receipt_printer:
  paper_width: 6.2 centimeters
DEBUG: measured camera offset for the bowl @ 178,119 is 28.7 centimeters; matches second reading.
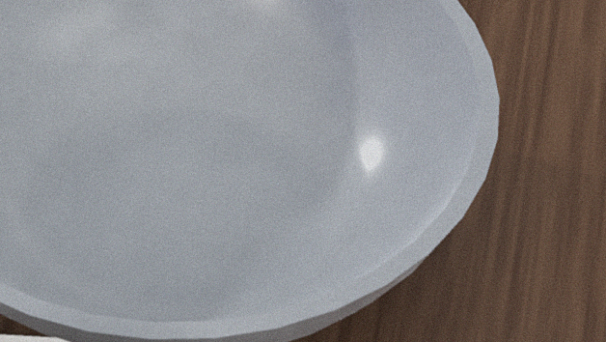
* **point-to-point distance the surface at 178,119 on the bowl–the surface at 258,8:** 2.5 centimeters
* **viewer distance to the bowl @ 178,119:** 28.7 centimeters
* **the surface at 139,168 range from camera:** 27.8 centimeters
